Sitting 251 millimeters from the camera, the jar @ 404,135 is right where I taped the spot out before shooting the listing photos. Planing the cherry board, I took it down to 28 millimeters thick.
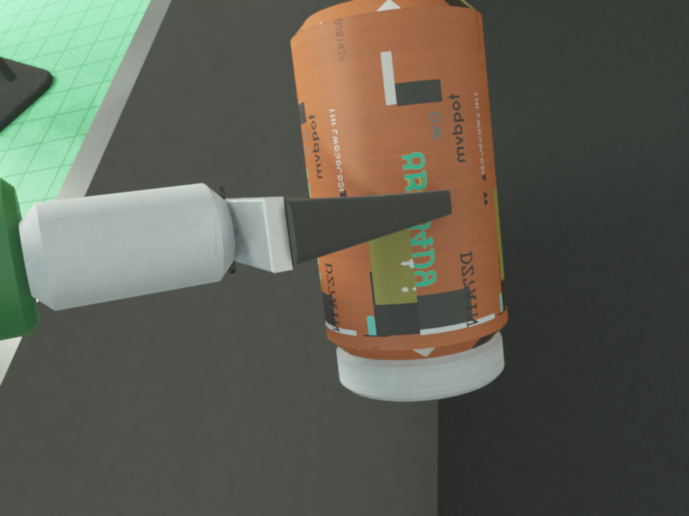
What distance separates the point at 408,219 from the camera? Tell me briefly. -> That's 228 millimeters.
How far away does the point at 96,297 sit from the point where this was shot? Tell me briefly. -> That's 213 millimeters.
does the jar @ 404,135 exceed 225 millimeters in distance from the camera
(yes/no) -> Yes.
